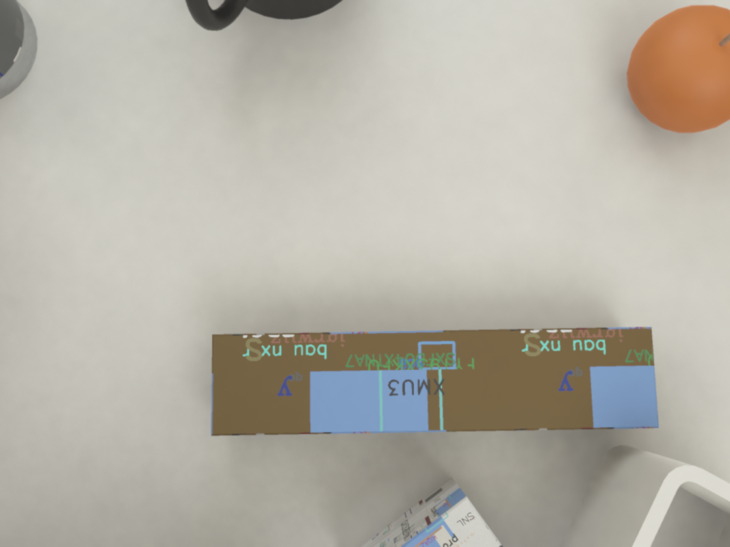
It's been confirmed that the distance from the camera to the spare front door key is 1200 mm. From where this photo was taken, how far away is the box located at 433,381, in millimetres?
In camera coordinates, the box located at 433,381 has a depth of 316 mm.
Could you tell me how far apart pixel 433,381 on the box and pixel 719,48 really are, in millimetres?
From pixel 433,381 on the box to pixel 719,48 it is 201 mm.
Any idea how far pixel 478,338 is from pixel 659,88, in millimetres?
The vector from pixel 478,338 to pixel 659,88 has a length of 148 mm.
